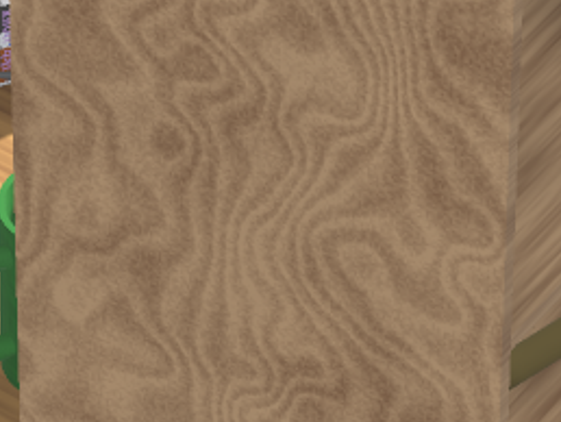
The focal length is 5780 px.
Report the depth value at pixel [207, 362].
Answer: 207 cm
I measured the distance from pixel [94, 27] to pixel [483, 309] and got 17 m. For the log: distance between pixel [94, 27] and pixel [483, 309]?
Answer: That 17 m doesn't fit this picture. I'd estimate 17 cm.
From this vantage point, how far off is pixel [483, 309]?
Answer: 199 cm
